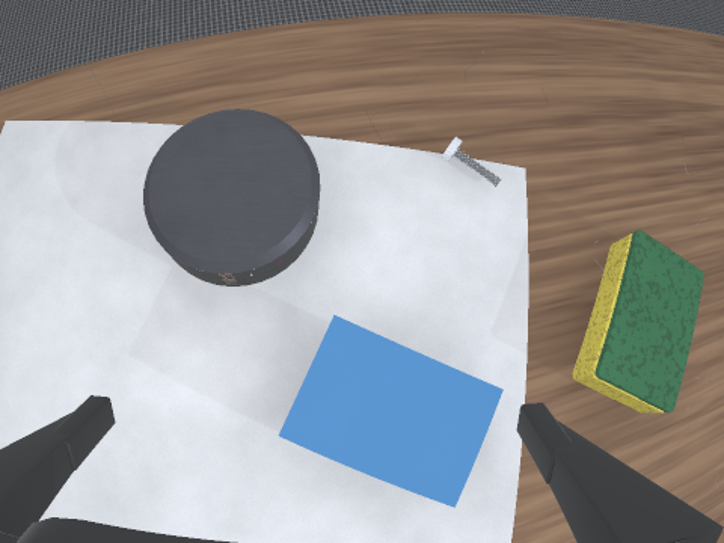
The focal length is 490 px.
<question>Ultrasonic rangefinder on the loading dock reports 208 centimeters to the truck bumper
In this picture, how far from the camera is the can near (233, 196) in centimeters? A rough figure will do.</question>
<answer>The camera is separated from the can near (233, 196) by 21 centimeters.</answer>
